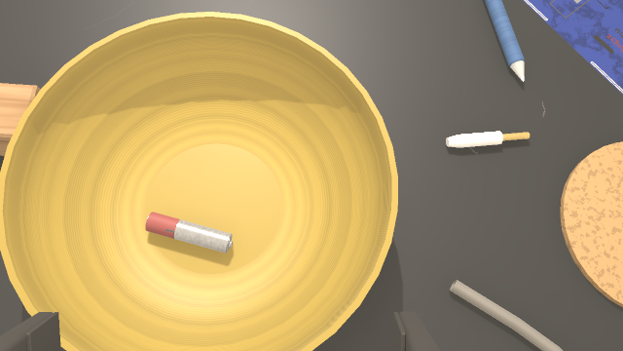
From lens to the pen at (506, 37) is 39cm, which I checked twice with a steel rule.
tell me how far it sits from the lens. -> 39cm
